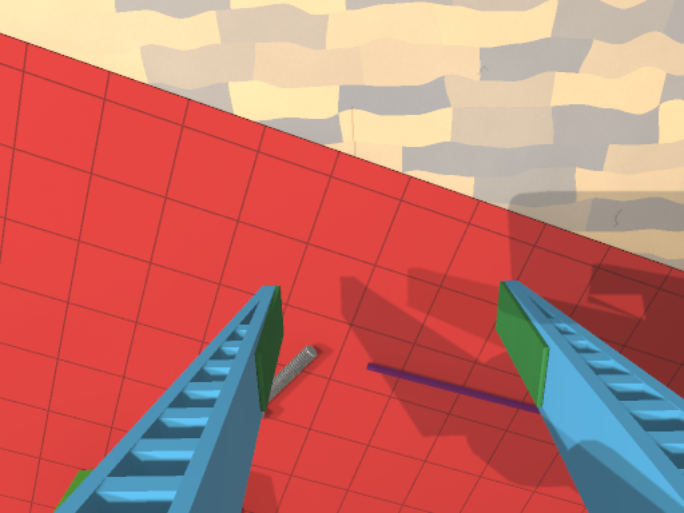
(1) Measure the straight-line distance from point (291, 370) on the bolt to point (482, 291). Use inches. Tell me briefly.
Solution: About 3.2 inches, straight-line.
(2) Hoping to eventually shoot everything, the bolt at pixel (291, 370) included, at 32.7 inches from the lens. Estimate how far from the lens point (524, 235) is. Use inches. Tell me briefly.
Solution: It's about 7.9 inches away.
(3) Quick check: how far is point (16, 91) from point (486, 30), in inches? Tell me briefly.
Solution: 6.3 inches
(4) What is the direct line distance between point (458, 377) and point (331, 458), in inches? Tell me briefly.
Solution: Estimated: 2.7 inches.
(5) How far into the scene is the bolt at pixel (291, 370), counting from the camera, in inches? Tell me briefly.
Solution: Around 8.4 inches.
